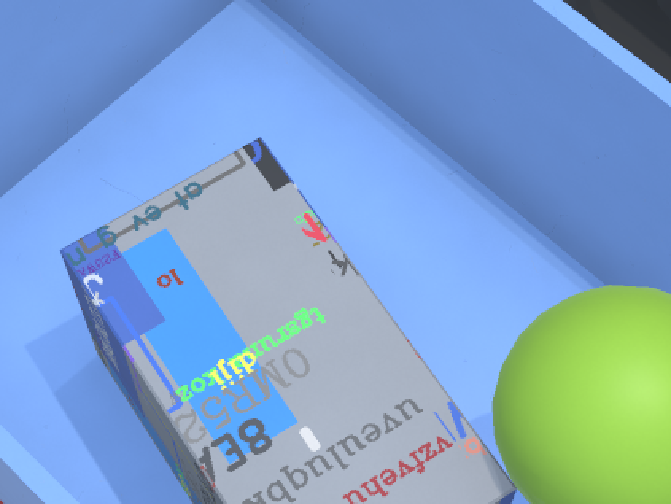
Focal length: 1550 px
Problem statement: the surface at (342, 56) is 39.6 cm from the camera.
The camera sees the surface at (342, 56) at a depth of 39.6 cm.
